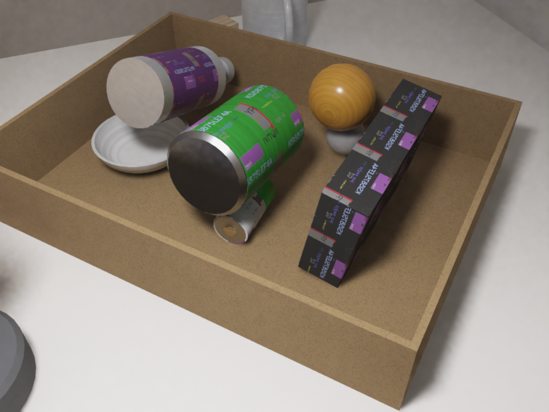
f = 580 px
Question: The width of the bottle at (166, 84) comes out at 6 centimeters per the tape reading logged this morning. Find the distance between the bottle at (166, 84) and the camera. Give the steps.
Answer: Real size ≈ 6.0 cm, as given
Edge pixels: (165, 51), (177, 116)
Size in the image = √((177 − 165)² + (116 − 51)²) = 66 px
Distance from the camera = focal length × real size ÷ size in the image = 580 × 6.0 ÷ 66 = 52.7 cm
